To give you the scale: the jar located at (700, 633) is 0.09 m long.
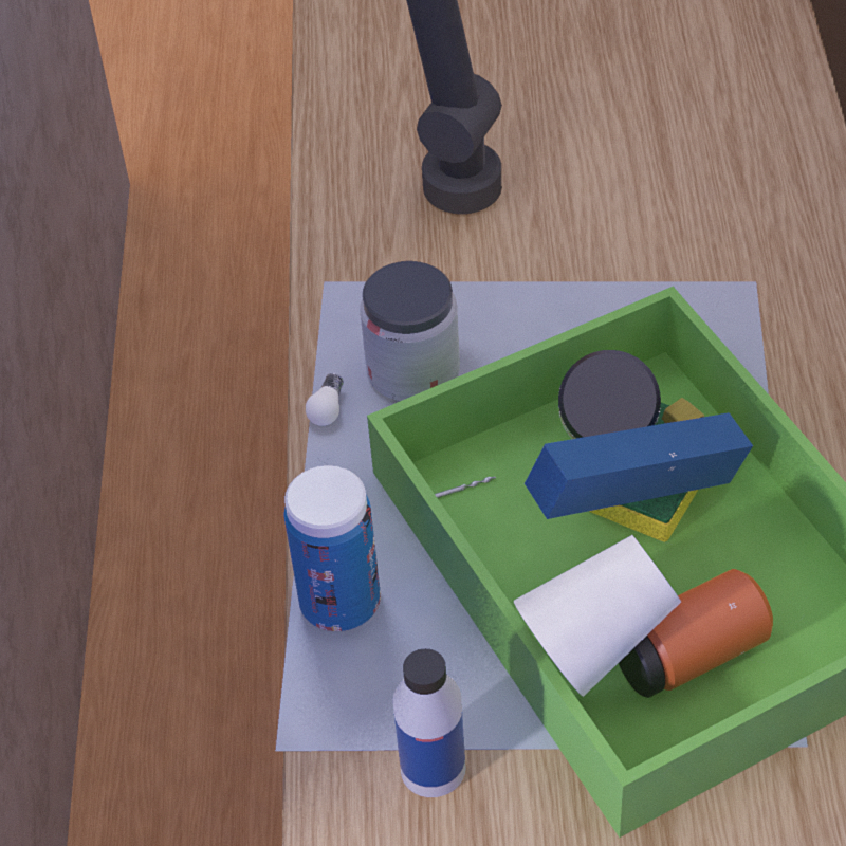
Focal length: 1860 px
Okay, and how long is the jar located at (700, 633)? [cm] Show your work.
Actual span = 9.0 cm, as given
There's nothing to calculate: the length is 9.0 cm.
